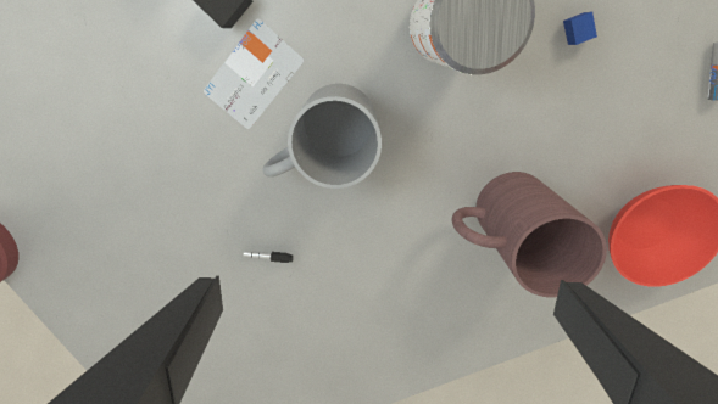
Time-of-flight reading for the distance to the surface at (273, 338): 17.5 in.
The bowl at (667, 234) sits 15.8 in from the camera.
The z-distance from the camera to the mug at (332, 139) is 14.4 in.
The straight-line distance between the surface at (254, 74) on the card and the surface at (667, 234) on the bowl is 15.4 in.
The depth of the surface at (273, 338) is 17.5 in.
